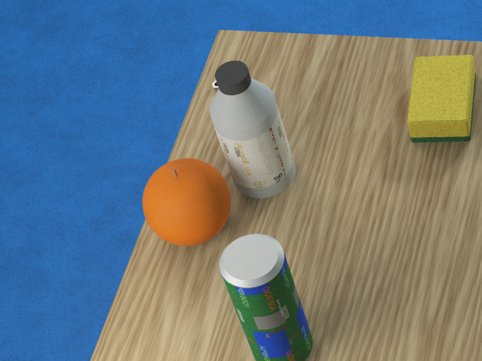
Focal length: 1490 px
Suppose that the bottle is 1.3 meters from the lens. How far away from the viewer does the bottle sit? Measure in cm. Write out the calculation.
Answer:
Distance = 130.0 cm (from the question)
There's nothing to calculate: the depth is 130.0 cm.
